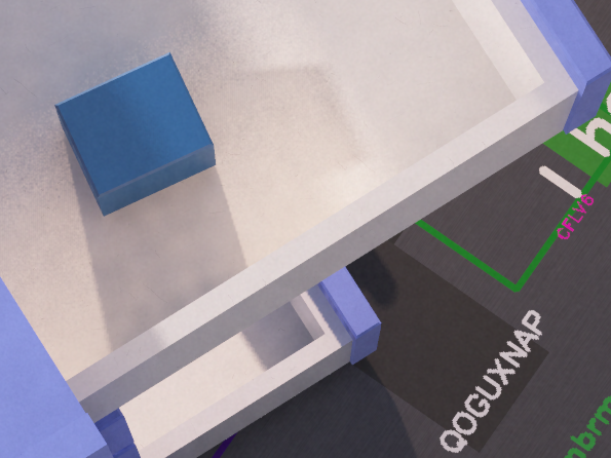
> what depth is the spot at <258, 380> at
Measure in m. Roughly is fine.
1.6 meters
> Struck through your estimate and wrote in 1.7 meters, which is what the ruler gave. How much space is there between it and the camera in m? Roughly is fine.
1.7 meters
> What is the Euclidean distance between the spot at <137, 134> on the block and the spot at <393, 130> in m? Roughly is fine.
0.1 meters
